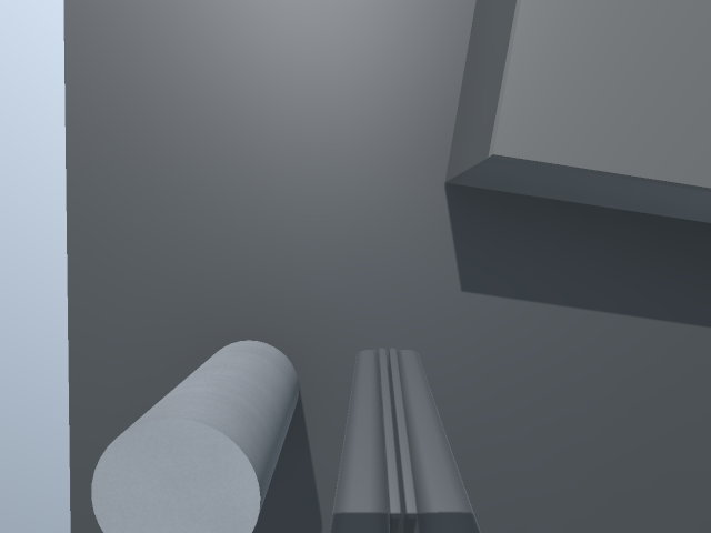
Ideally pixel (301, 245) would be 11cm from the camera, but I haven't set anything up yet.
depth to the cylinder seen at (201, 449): 8cm
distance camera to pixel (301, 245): 13cm
